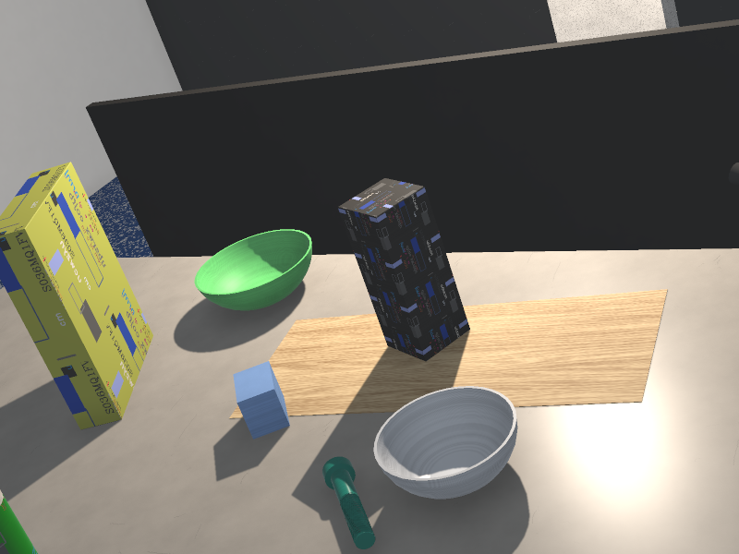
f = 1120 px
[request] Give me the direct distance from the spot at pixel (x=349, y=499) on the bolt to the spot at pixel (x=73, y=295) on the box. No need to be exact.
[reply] 0.47m.
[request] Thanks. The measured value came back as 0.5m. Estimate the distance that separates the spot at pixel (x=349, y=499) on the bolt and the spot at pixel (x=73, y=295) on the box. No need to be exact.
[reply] 0.5m.
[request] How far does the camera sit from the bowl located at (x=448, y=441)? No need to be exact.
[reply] 1.18m.
